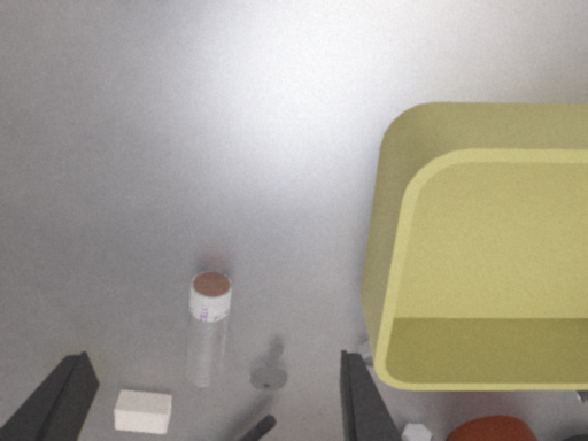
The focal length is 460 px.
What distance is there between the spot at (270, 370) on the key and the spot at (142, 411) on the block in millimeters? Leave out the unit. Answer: 84
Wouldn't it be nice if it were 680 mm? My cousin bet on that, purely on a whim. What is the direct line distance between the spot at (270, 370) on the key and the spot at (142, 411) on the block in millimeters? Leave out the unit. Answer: 84
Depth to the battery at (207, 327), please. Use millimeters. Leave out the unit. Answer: 240
